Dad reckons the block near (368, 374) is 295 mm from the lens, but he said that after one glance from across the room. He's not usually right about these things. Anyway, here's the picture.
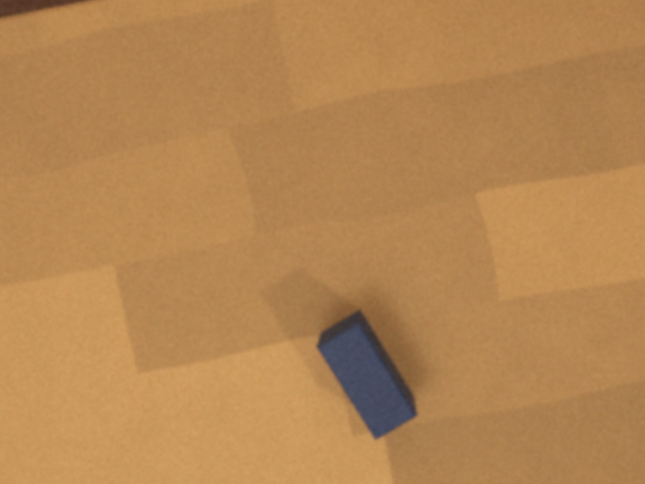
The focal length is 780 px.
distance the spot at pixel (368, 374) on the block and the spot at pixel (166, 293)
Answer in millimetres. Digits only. 105
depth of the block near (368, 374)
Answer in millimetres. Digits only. 343
